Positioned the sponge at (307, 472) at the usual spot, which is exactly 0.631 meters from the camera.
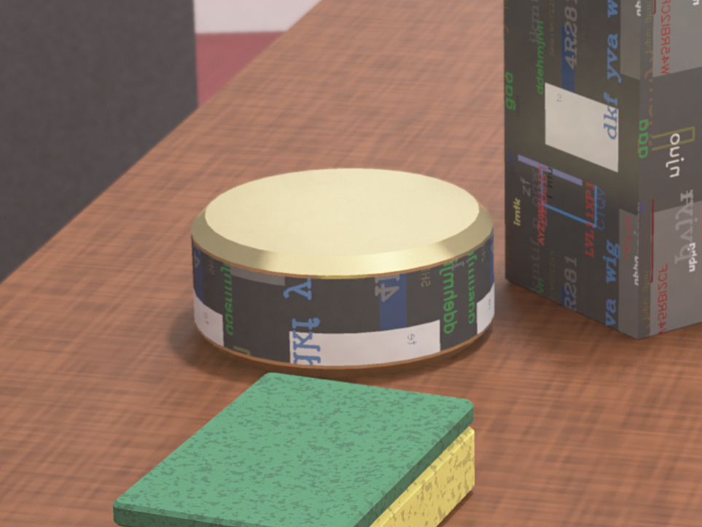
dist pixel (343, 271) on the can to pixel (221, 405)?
0.041 meters.
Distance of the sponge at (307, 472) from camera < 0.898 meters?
Yes.
